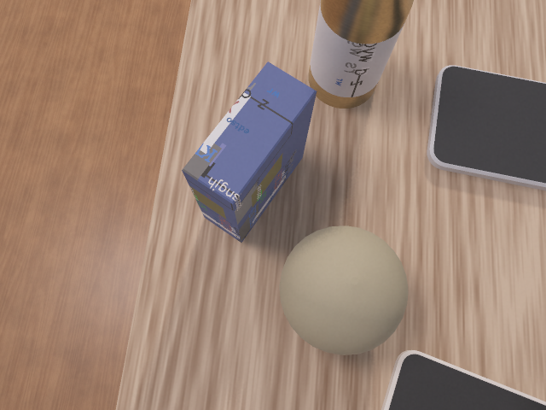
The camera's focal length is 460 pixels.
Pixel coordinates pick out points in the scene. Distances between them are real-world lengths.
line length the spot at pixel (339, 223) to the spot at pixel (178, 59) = 38.1 inches
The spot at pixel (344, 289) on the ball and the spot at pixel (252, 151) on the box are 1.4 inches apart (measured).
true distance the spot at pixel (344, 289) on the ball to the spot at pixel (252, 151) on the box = 1.4 inches
